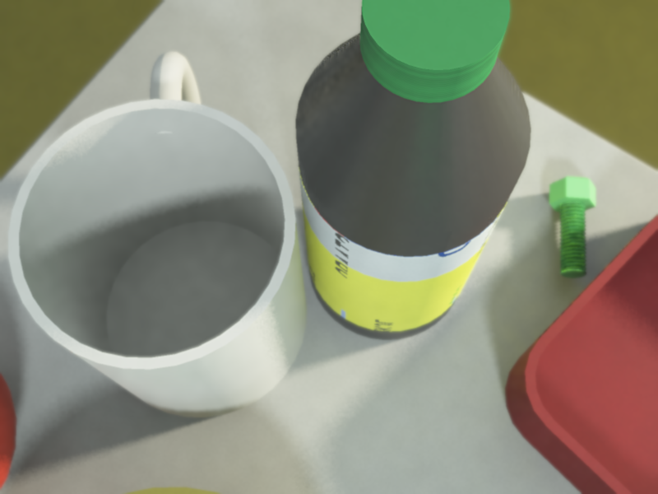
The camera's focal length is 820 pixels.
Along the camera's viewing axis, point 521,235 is 33cm out.
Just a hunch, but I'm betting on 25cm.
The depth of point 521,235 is 33cm.
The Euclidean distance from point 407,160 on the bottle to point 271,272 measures 14cm.
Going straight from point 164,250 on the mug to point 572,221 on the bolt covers 16cm.
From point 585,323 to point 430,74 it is 18cm.
